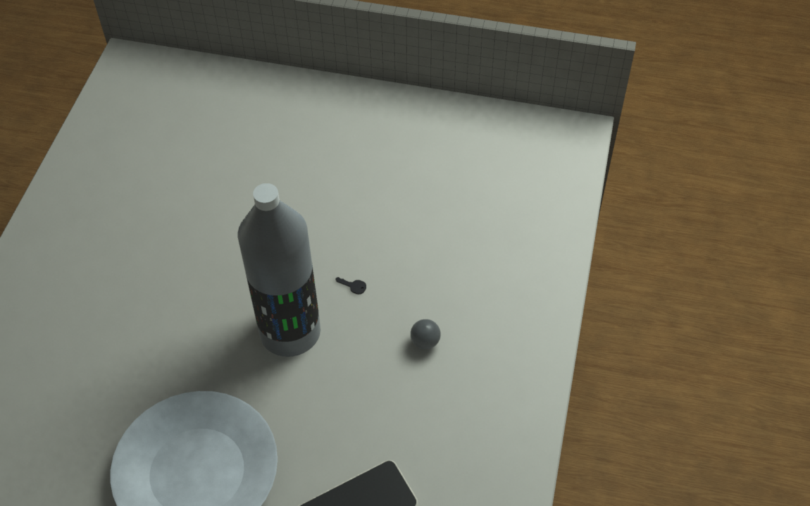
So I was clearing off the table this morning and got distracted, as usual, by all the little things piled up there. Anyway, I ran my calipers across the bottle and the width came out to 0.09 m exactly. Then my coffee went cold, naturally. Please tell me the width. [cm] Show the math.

Real size ≈ 9.0 cm (as stated)
There's nothing to calculate: the width is 9.0 cm.
